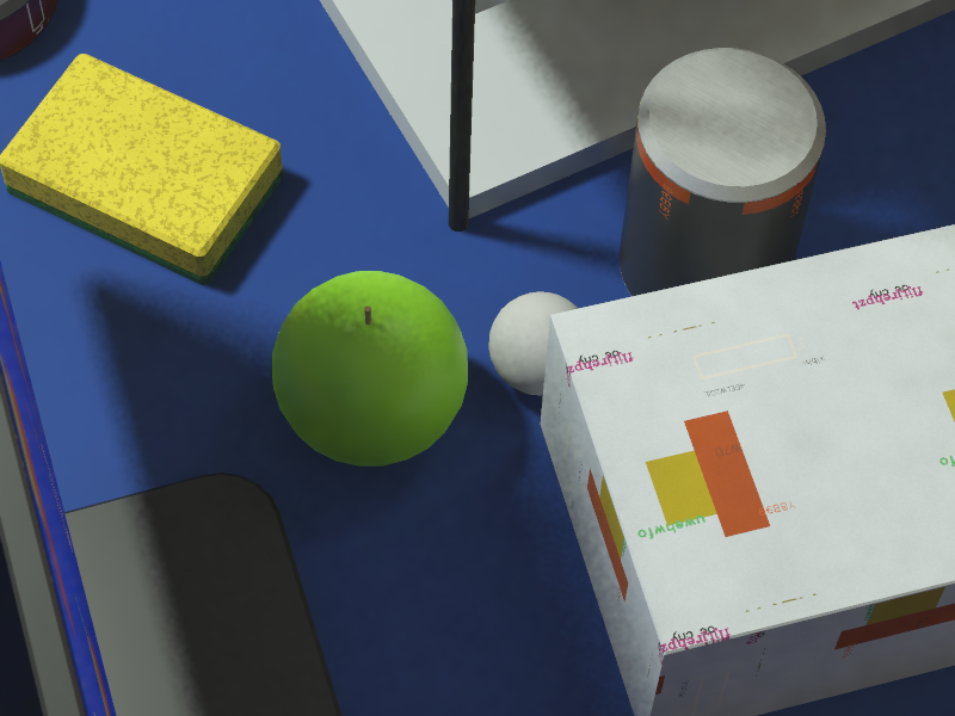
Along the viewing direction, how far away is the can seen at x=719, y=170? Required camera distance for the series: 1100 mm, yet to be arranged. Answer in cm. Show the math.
True span ≈ 7.1 cm
Endpoints: (632, 165), (811, 189)
Span in the image = sqrt((811 - 632)^2 + (189 - 165)^2) = 181 px
Focal length ≈ 2340 px
Distance = focal length * true span / span in the image = 2340 * 7.1 / 181 = 91.8 cm
